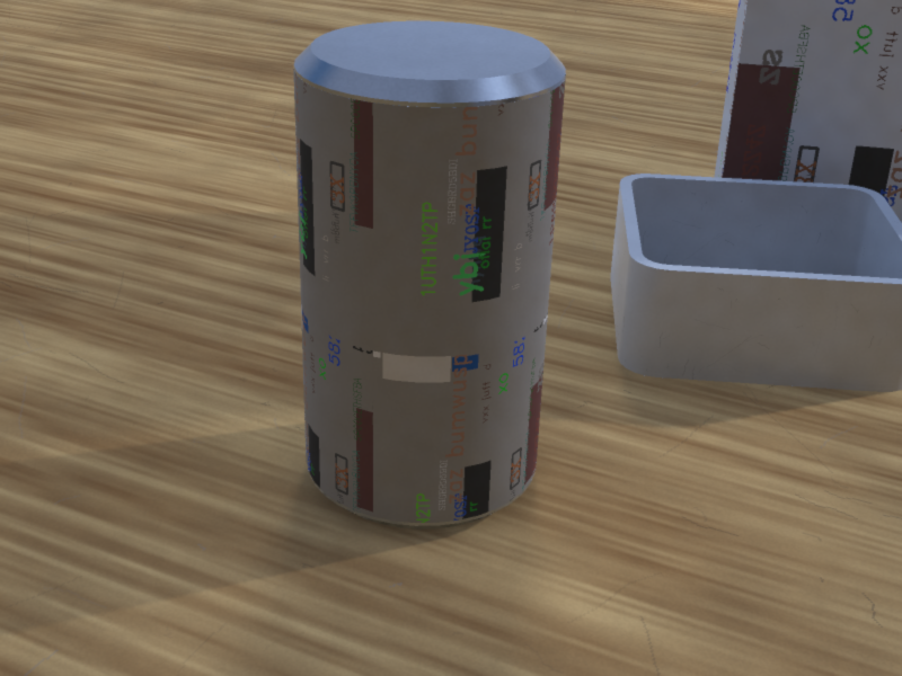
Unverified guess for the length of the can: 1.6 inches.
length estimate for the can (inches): 5.2
